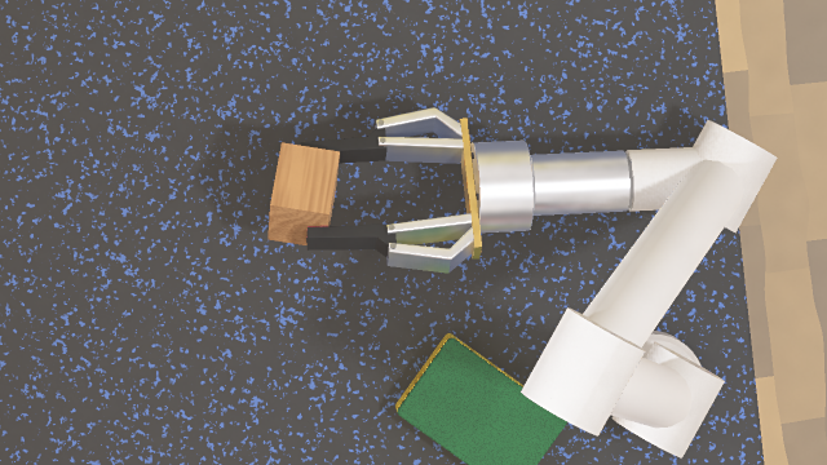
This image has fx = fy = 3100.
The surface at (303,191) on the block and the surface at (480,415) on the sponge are 0.8 feet apart.
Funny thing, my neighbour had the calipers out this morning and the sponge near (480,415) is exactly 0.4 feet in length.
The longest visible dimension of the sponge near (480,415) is 0.4 feet.
